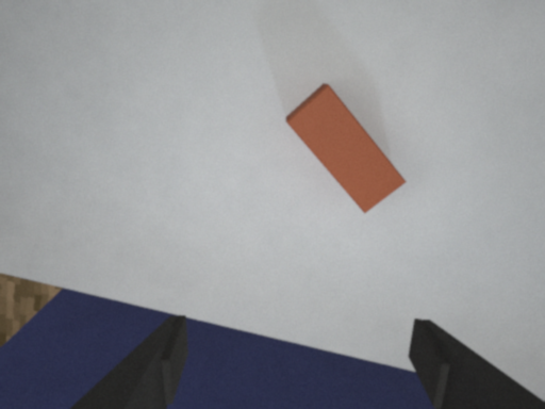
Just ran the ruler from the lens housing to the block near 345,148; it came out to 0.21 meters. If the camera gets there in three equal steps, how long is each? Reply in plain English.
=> That comes to 0.07 meters.
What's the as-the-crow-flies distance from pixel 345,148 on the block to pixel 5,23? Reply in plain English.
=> It comes to 0.217 meters.
